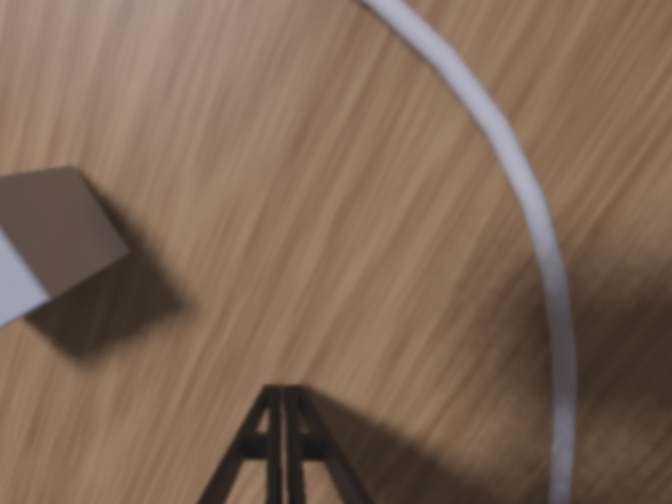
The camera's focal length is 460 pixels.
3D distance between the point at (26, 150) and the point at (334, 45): 2.9 inches
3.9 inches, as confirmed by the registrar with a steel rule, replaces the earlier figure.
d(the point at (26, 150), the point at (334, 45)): 3.9 inches
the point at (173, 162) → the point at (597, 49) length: 4.6 inches
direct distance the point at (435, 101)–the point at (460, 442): 4.3 inches
